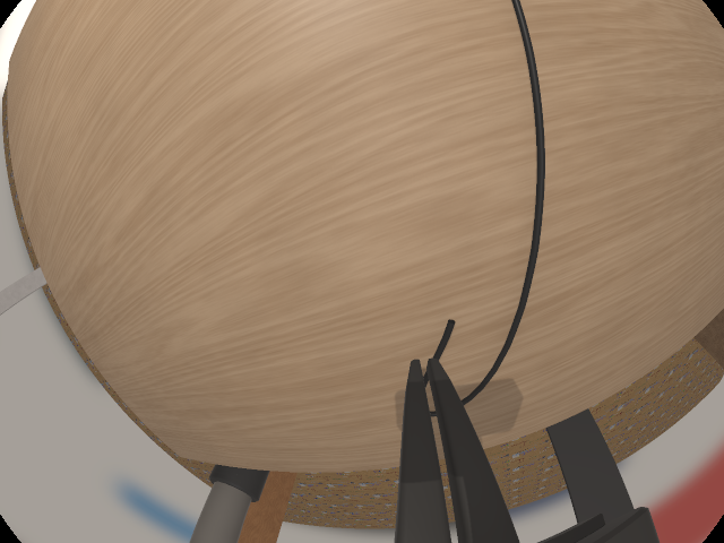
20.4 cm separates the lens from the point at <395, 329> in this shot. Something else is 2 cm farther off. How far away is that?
22.4 cm
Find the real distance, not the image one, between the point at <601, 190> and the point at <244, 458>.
Approximately 57 cm
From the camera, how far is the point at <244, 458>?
Approximately 35.1 cm
